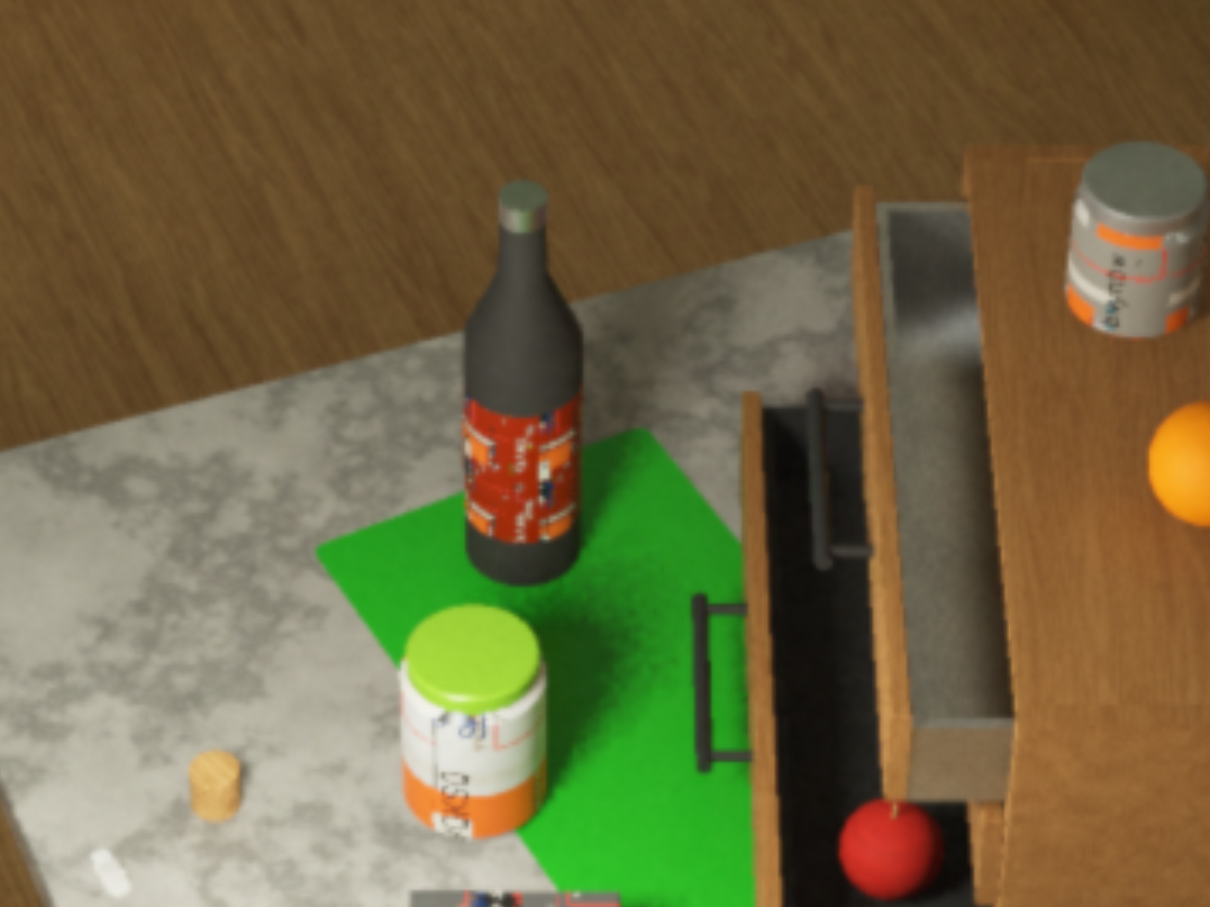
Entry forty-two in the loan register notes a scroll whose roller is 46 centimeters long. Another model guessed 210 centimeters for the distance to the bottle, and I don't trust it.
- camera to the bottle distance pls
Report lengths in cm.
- ~310 centimeters
